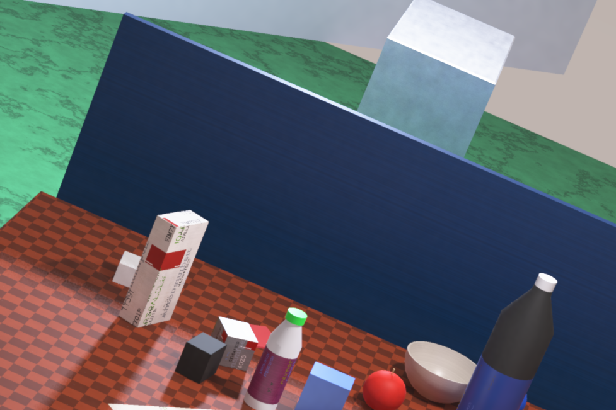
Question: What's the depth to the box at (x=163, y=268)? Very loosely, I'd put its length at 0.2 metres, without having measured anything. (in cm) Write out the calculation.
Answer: True size ≈ 19.2 cm
Edges: (140, 326), (186, 210)
Size in pixels = sqrt((186 - 140)^2 + (326 - 210)^2) = 125 px
Focal length ≈ 2180 px
Distance from the camera = focal length * true size / size in pixels = 2180 * 19.2 / 125 = 334.8 cm
